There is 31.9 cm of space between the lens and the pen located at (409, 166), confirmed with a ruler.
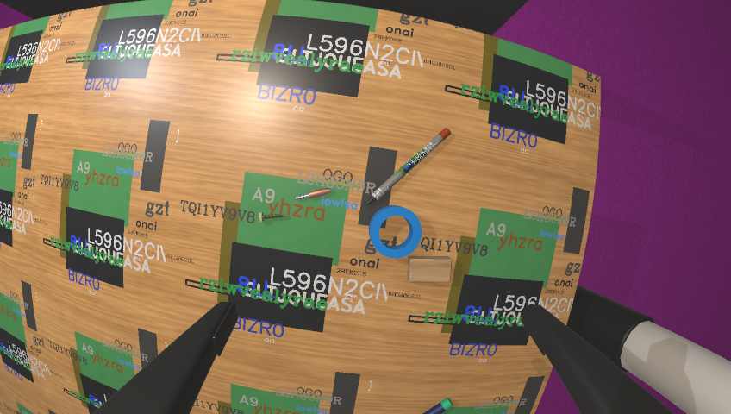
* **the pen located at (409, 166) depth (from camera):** 31.9 cm
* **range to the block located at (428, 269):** 31.9 cm
